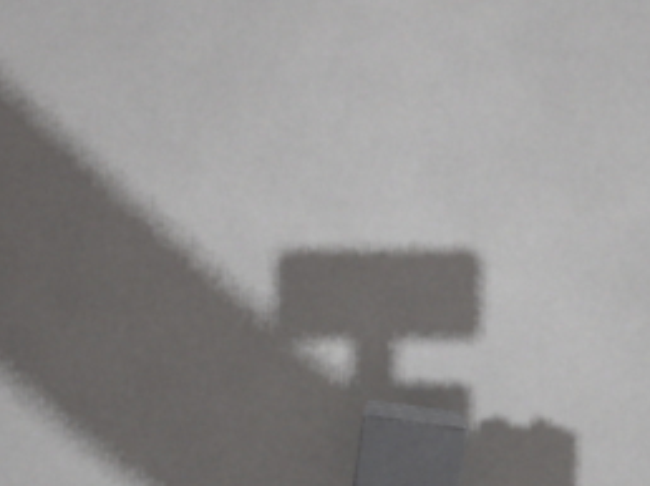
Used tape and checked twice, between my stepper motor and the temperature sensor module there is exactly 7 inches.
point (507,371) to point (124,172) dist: 7 inches
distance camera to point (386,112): 12 inches
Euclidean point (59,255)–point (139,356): 2 inches
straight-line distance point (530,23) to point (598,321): 5 inches
